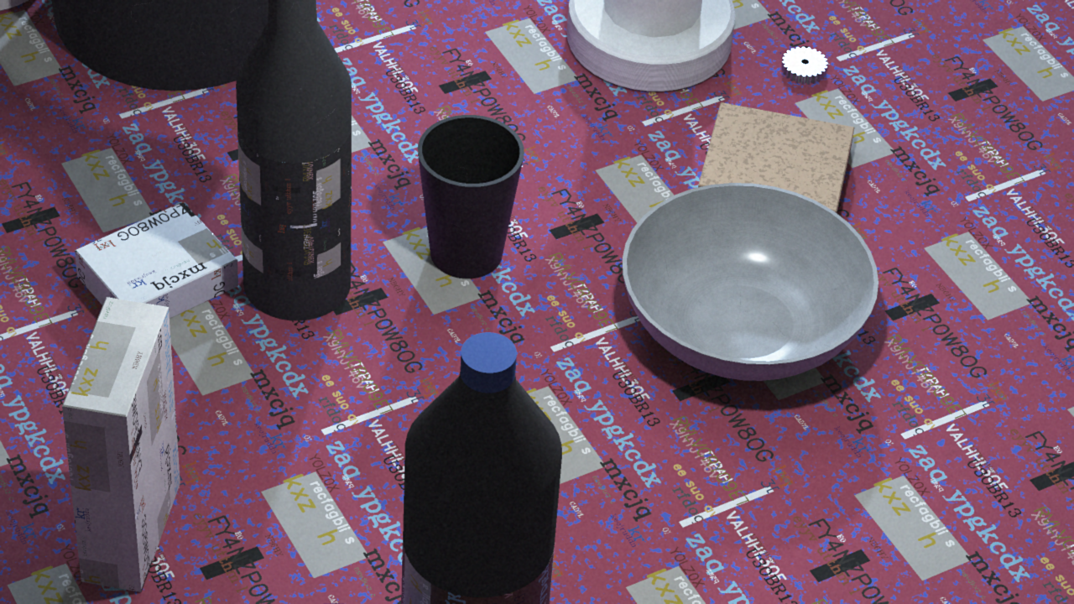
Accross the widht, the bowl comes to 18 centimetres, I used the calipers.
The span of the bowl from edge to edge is 18 centimetres.
